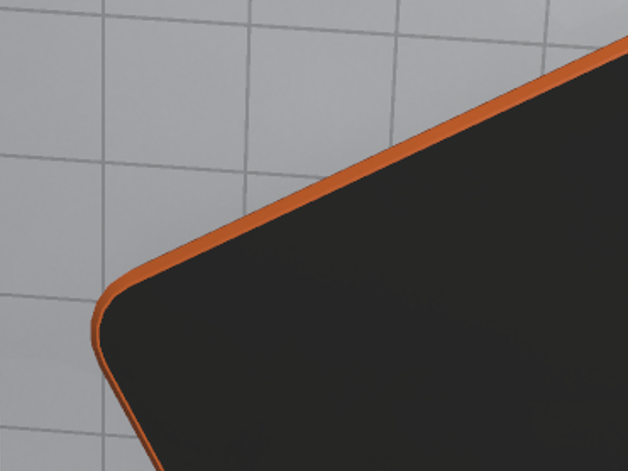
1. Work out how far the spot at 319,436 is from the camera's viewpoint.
15.6cm.
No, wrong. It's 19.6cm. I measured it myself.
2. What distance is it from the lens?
19.6cm.
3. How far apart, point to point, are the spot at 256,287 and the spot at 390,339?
2.6cm.
